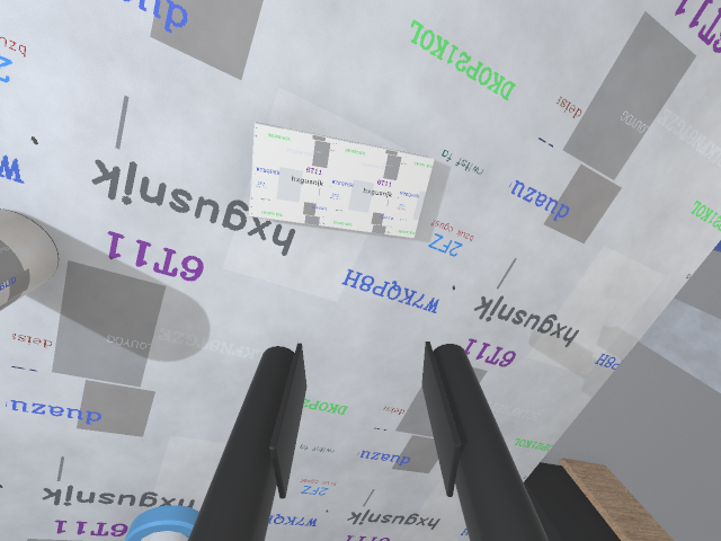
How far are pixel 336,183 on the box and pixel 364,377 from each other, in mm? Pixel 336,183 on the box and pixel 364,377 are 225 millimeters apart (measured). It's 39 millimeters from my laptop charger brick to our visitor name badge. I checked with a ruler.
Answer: 225 millimeters
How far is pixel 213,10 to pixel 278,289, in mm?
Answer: 216 millimeters
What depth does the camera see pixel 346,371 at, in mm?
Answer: 371 millimeters
